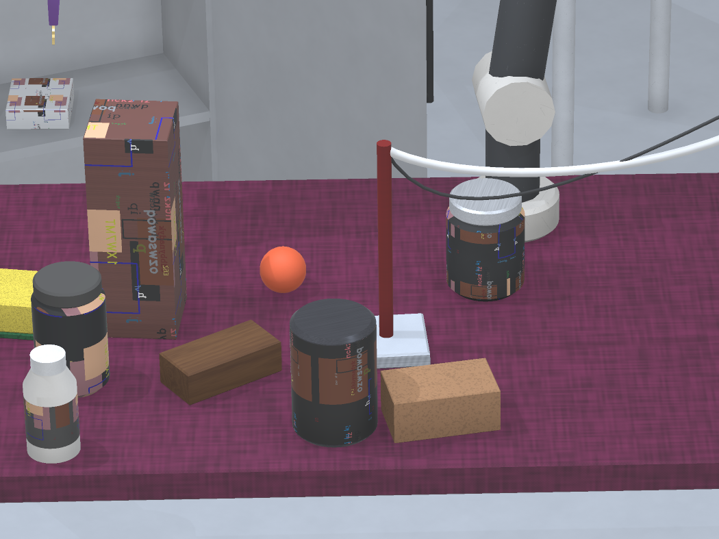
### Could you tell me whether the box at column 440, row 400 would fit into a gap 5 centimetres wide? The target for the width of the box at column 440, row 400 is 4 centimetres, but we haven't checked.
No.

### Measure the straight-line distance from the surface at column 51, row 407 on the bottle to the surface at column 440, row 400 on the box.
33 centimetres.

